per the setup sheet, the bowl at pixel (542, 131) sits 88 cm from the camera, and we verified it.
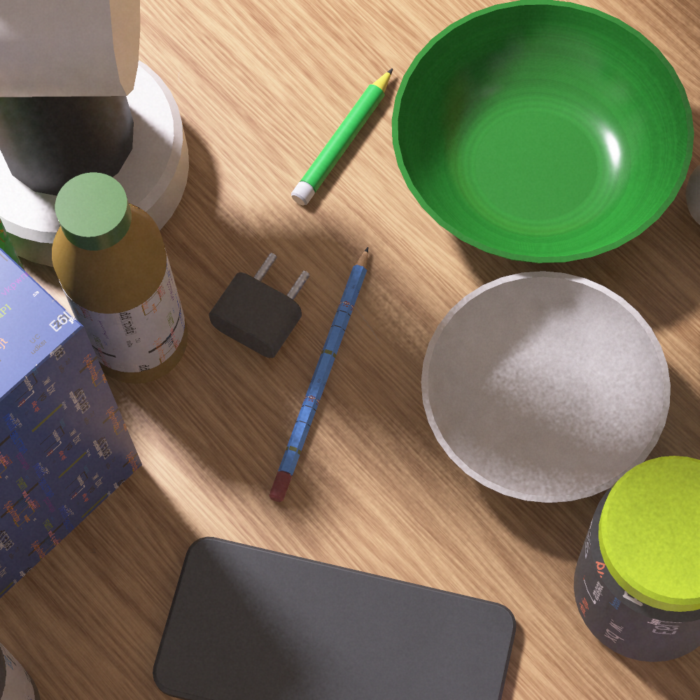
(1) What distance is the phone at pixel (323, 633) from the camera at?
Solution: approximately 77.9 cm
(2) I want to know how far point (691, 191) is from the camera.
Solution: approximately 83.9 cm
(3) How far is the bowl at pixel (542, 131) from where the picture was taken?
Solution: 88 cm
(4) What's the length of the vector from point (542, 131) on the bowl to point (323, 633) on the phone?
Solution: approximately 28.1 cm
